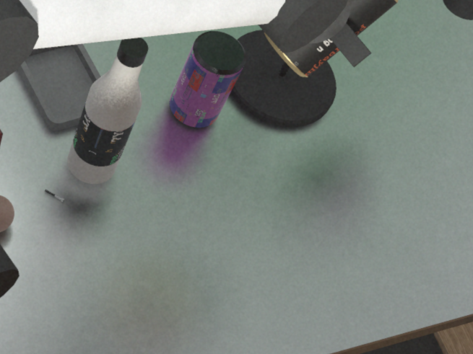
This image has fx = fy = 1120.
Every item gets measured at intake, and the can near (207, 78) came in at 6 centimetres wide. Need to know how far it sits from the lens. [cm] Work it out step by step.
Real size = 6.0 cm (your figure)
Edge pixels: (183, 67), (230, 91)
Size in the image = √((230 - 183)² + (91 - 67)²) = 53 px
Distance from the camera = focal length × real size / size in the image = 1120 × 6.0 / 53 = 126.8 cm
